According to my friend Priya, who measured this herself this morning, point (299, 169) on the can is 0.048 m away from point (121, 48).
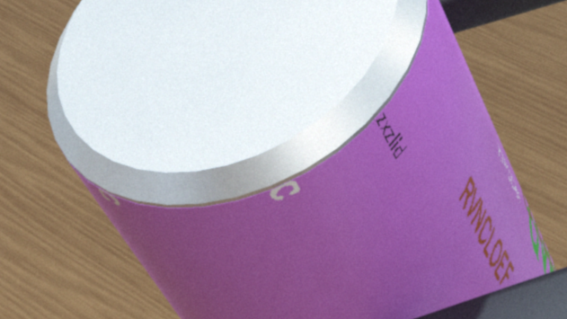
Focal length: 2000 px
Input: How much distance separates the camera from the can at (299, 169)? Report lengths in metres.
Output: 0.338
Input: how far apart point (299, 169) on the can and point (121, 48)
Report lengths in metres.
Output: 0.048
